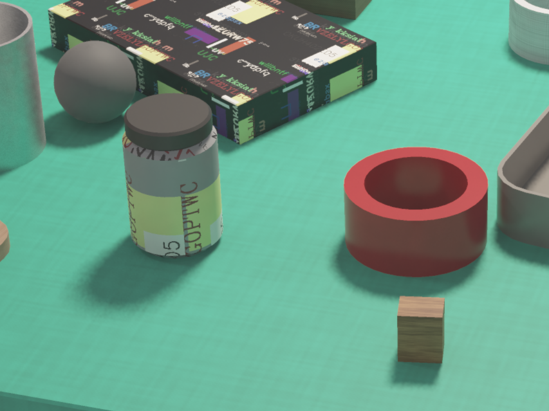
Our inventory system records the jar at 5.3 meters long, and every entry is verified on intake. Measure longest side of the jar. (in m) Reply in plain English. I think there's been a mix-up: it looks like 0.12 meters, not 5.3 meters.
